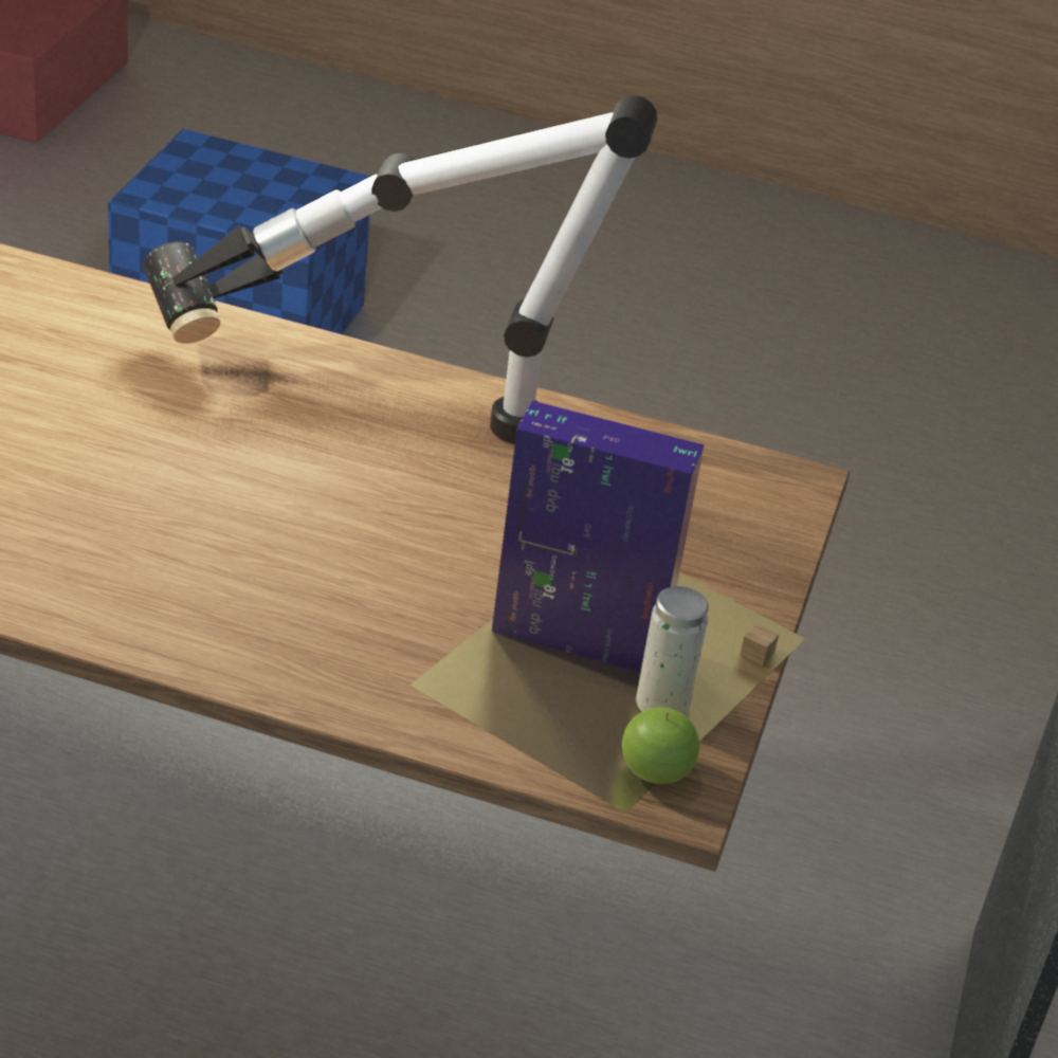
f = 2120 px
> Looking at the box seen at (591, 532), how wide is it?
Edge to edge, the box seen at (591, 532) spans 0.2 meters.
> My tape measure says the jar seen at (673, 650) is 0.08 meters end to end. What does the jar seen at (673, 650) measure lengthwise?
The true length of the jar seen at (673, 650), not its pixel size, is 0.08 meters.
